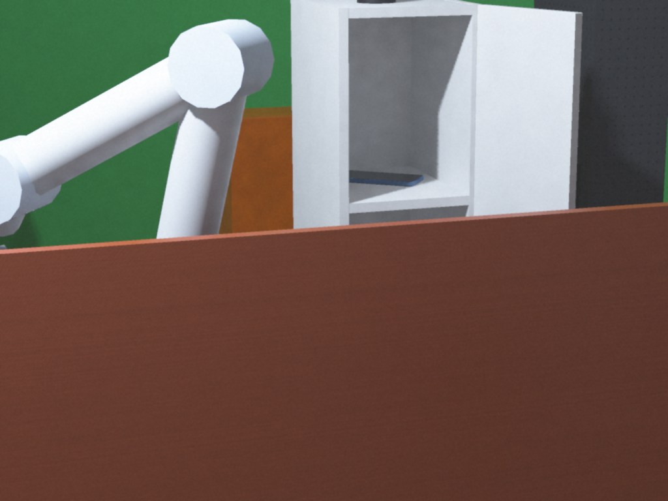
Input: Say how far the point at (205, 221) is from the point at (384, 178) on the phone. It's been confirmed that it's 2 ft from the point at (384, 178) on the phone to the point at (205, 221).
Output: 2 ft
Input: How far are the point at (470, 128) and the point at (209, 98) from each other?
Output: Around 2 ft
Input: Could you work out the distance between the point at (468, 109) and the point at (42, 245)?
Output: Around 11.7 ft
